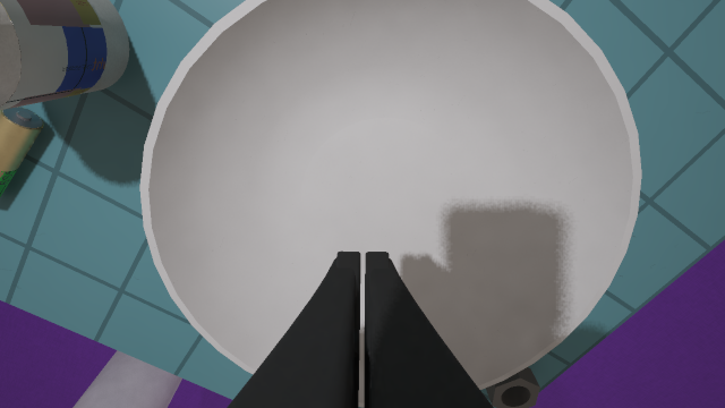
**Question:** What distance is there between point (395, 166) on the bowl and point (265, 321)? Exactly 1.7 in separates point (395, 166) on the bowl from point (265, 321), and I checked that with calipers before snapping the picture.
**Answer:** 1.7 in

